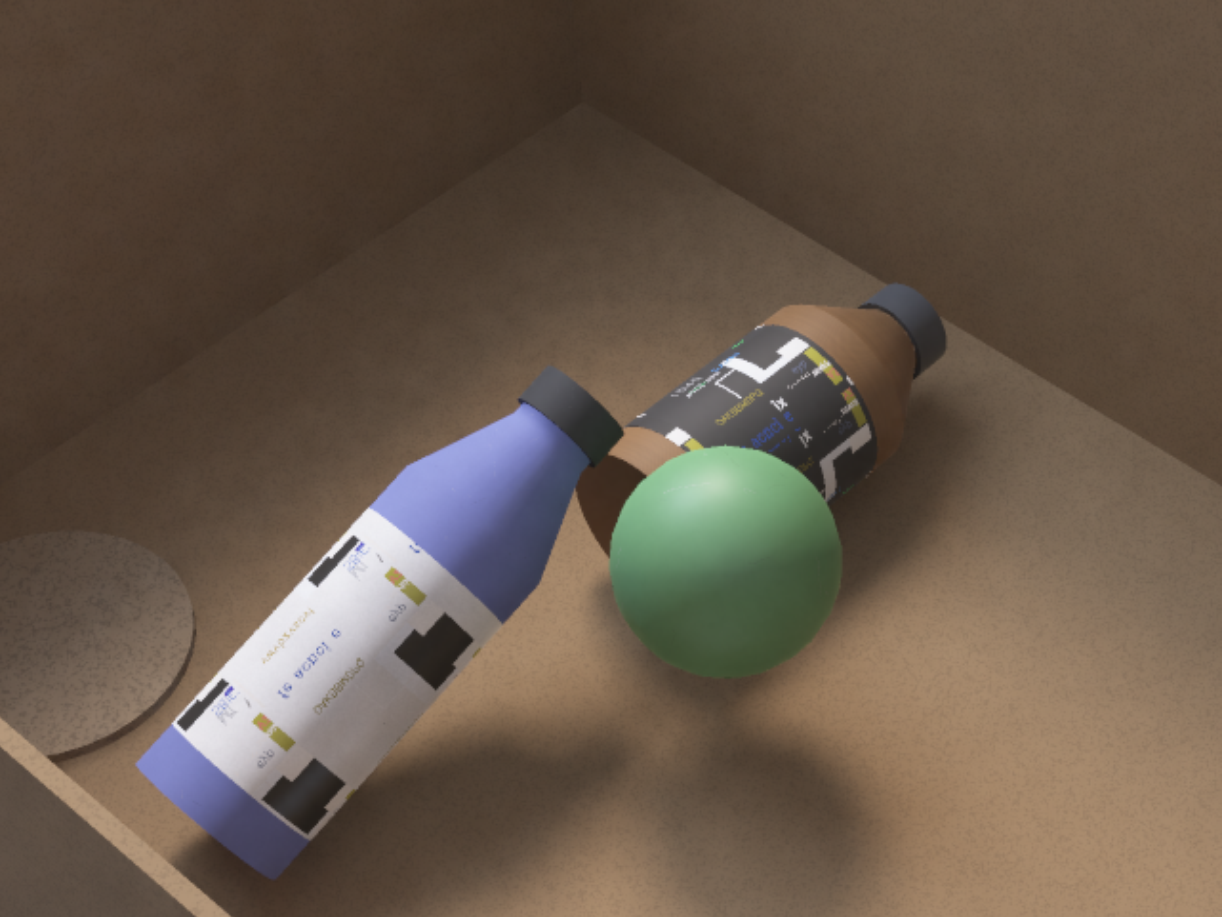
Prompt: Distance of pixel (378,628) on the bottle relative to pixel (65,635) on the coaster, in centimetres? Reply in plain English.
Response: Estimated: 14.1 cm.

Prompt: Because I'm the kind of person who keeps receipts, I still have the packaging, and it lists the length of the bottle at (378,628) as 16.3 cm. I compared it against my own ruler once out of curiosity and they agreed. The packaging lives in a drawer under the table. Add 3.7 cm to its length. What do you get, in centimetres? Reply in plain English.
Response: Going by the figure you gave, it's 20 cm.

